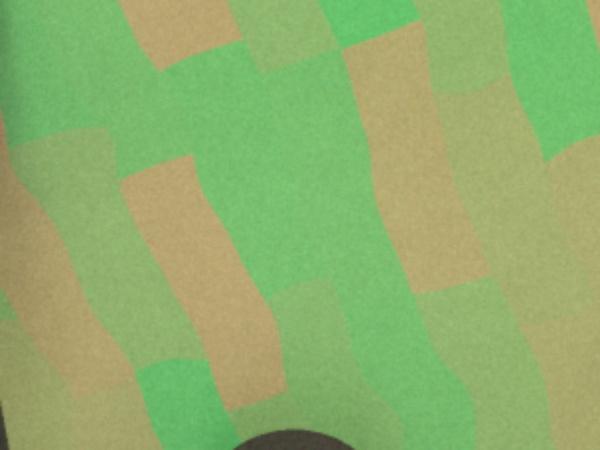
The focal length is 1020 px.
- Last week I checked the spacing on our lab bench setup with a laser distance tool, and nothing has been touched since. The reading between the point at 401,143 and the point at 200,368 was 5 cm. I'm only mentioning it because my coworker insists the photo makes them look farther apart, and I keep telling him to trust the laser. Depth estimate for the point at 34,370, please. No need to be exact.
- 17 cm
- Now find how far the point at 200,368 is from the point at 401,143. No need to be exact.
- 5 cm
